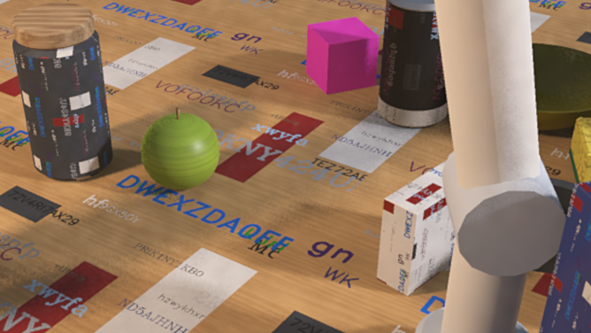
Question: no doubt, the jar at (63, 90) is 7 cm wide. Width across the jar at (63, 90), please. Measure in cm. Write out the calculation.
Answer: Real size = 7.0 cm (from the question)
There's nothing to calculate: the width is 7.0 cm.
